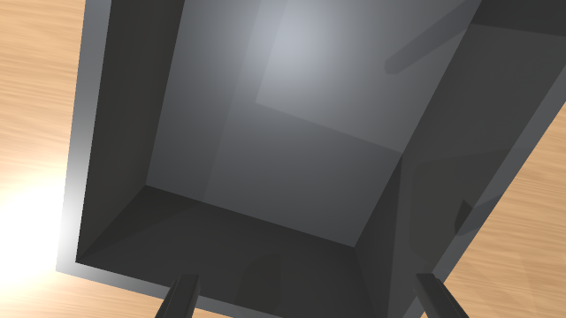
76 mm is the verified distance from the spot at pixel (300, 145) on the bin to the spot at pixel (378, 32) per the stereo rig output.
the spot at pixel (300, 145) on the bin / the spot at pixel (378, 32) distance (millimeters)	76
